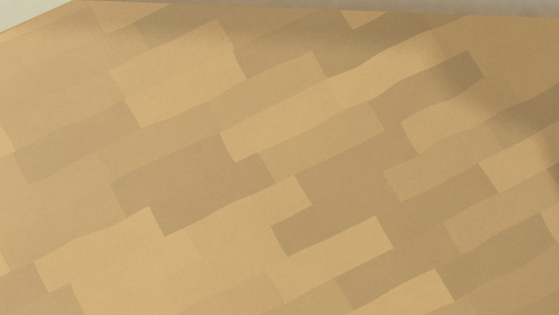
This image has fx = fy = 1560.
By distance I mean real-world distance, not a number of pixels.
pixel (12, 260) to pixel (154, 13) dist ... 12.8 centimeters
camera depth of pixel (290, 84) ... 67.9 centimeters
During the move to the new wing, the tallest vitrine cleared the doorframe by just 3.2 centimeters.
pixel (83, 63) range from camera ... 67.5 centimeters
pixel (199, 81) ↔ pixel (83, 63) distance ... 5.1 centimeters
